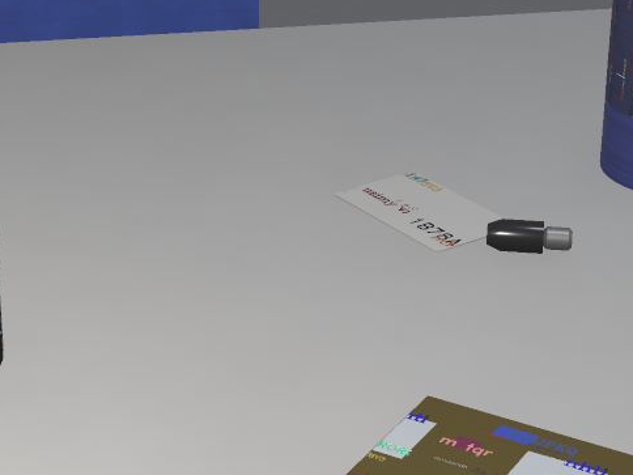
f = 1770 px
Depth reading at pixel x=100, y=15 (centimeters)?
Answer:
233.2 centimetres
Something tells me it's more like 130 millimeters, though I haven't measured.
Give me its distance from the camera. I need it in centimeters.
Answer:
233.2 centimetres
